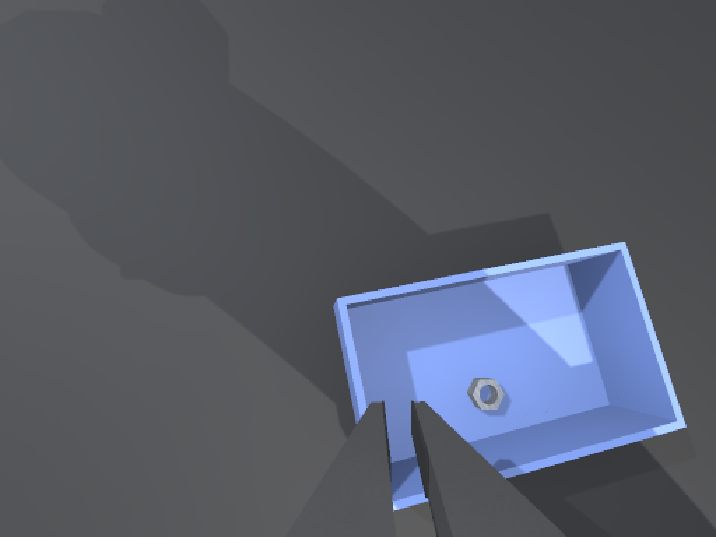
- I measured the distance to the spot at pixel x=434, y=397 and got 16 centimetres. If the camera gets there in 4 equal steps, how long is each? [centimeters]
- 4 centimetres
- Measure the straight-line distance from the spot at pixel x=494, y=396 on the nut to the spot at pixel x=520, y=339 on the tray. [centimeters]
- 3 centimetres
